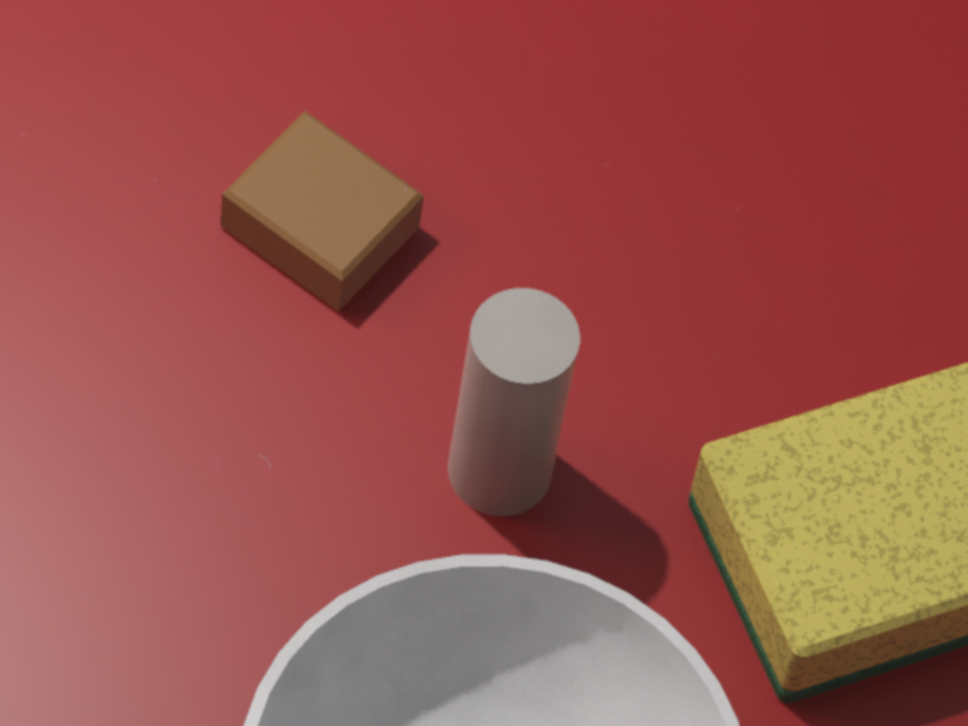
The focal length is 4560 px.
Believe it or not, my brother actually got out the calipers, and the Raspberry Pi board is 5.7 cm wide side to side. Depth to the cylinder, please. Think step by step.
Real size ≈ 2.6 cm
Opposite edges: (461, 392), (564, 412)
Size in the image = √((564 - 461)² + (412 - 392)²) = 105 px
Distance from the camera = focal length × real size / size in the image = 4560 × 2.6 / 105 = 112.9 cm
